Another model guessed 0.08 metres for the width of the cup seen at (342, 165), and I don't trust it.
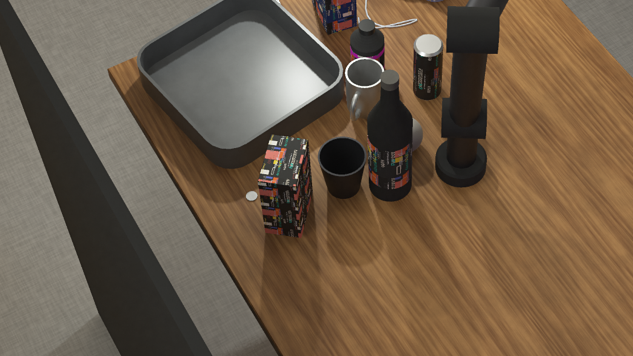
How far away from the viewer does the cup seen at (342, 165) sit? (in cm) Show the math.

Physical size ≈ 7.5 cm
Edge pixels: (321, 167), (364, 167)
Size in pixels = 364 − 321 = 43 px
Focal length ≈ 1330 px
Distance from the camera = focal length × physical size ÷ size in pixels = 1330 × 7.5 ÷ 43 = 232.0 cm
